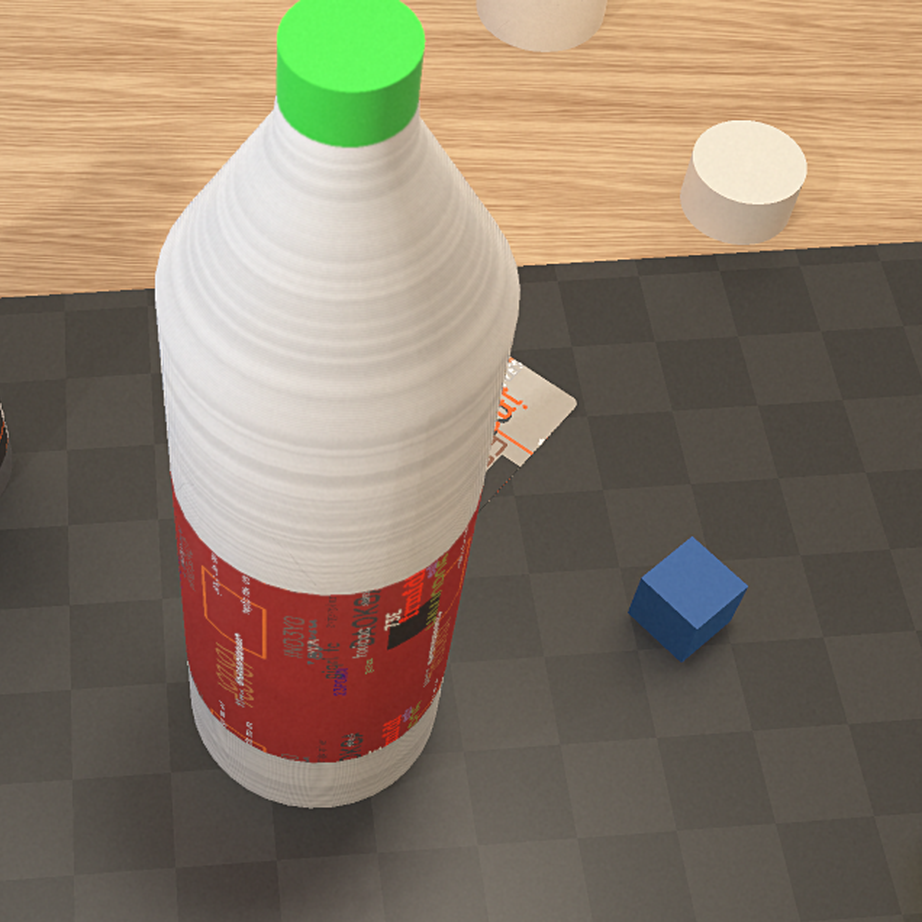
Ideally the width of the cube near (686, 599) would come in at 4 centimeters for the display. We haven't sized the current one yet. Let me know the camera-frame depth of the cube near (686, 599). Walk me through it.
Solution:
Actual span ≈ 3.5 cm
Opposite edges: (651, 633), (721, 563)
Apparent span = √((721 - 651)² + (633 - 563)²) = 99 px
Focal length ≈ 1690 px
Distance from the camera = focal length × actual span / apparent span = 1690 × 3.5 / 99 = 59.7 cm
